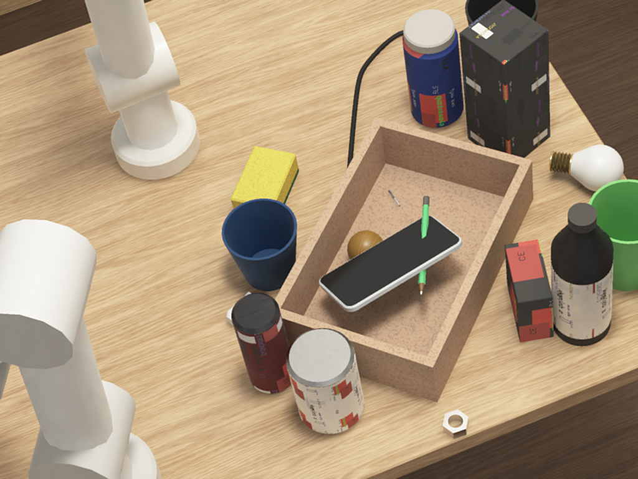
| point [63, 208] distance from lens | 2.05 metres |
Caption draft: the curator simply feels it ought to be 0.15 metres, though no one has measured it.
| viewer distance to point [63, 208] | 2.05 metres |
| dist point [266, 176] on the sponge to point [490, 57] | 0.32 metres |
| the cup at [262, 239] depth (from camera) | 1.96 metres |
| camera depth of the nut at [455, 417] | 1.8 metres |
